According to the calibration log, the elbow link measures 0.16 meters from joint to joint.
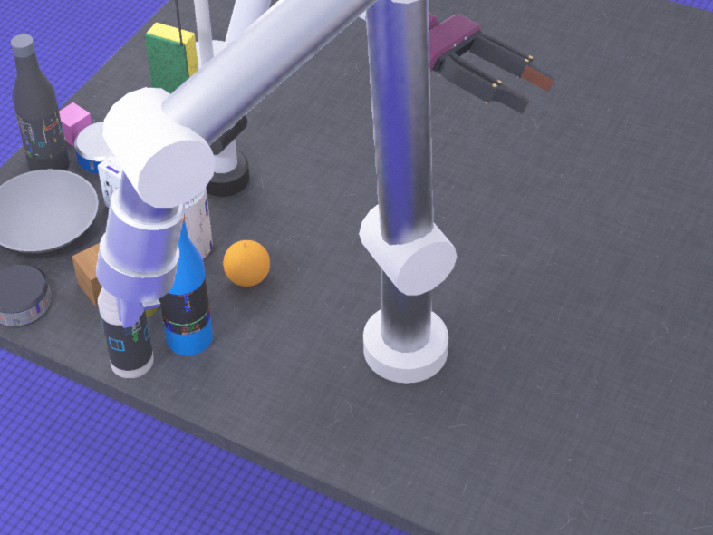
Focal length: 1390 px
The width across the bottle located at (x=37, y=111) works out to 0.06 meters.
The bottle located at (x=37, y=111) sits 1.93 meters from the camera.
